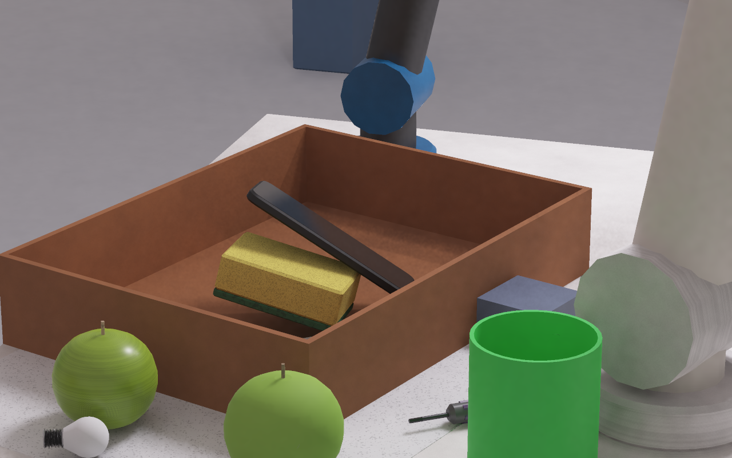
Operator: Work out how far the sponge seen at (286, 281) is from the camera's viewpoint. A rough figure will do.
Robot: Around 6 ft
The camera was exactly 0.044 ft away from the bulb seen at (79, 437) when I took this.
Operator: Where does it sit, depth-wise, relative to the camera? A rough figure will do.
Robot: 0.044 ft can't be right. It looks like about 5 ft.
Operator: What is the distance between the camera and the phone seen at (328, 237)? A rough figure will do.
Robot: Around 6 ft
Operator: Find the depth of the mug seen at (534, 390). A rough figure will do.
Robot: Around 5 ft
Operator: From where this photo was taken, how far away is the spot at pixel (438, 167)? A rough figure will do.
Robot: Around 7 ft
